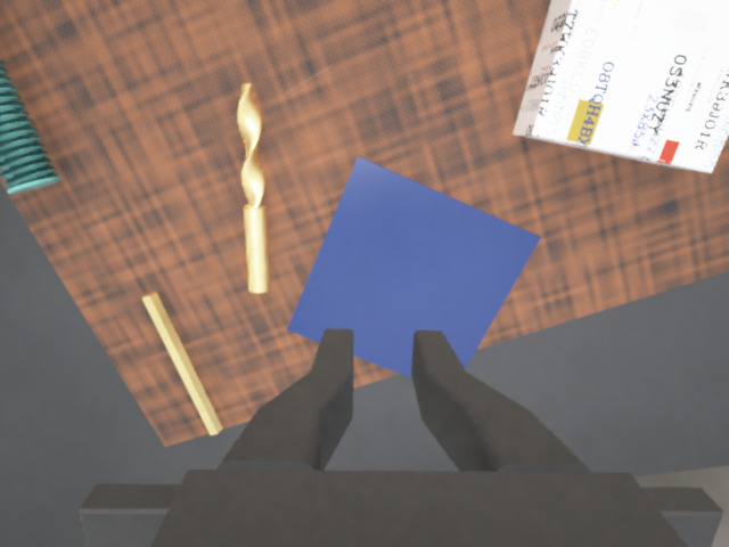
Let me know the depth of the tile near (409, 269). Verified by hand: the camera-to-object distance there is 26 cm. The stated value is 26 cm.
